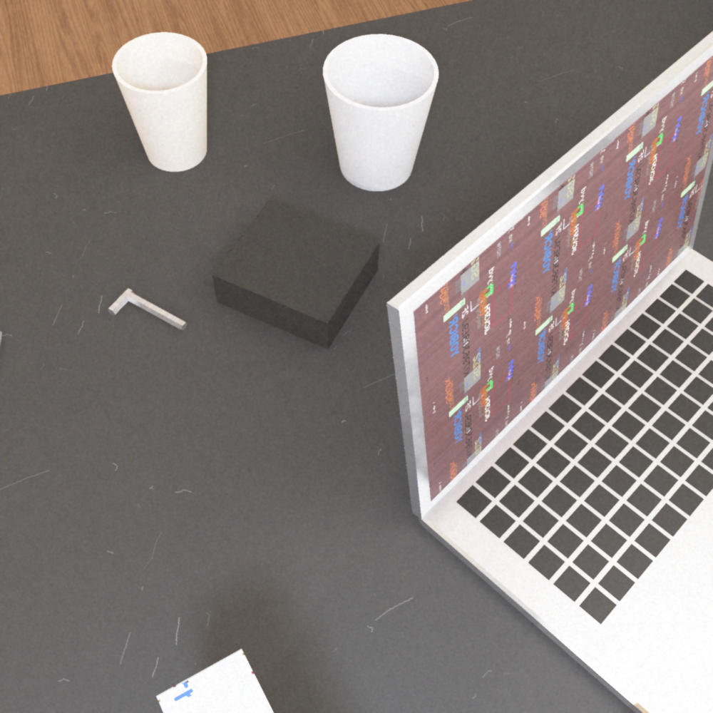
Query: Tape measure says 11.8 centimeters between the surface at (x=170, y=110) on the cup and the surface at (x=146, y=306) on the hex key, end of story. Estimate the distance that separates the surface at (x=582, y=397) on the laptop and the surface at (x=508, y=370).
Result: Around 7.2 centimeters
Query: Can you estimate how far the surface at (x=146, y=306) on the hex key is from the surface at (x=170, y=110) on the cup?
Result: 11.8 centimeters
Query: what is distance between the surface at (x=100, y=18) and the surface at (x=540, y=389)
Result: Around 143.4 centimeters
